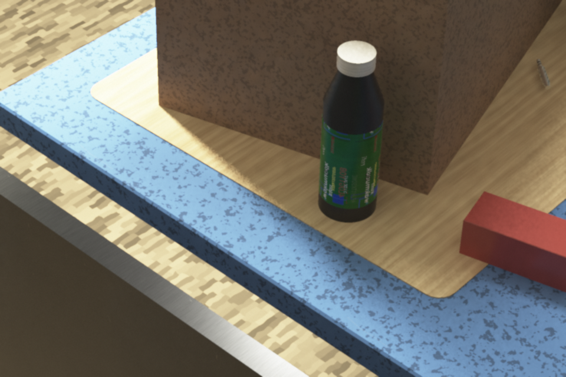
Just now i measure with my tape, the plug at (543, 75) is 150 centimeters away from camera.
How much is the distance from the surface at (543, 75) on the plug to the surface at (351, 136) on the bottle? 29.6 centimeters
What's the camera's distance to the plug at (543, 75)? It's 150 centimeters away.
